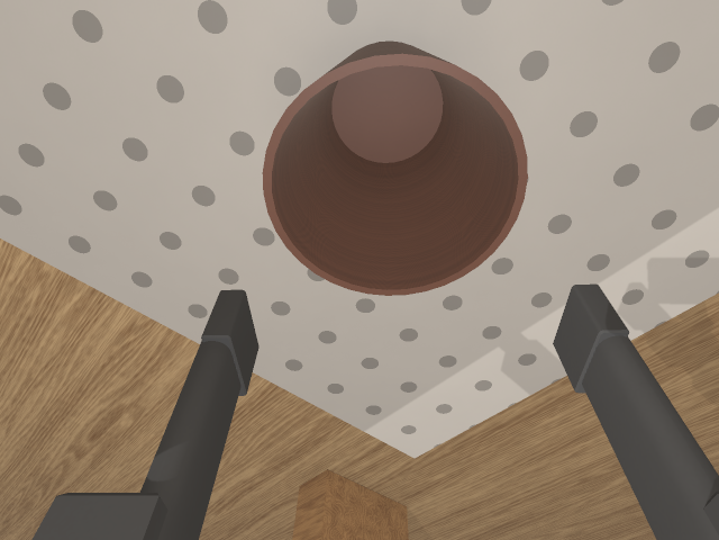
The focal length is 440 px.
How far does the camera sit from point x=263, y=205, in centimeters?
26 cm
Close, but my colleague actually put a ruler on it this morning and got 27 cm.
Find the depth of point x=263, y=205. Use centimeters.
27 cm
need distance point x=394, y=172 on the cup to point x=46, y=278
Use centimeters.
145 cm
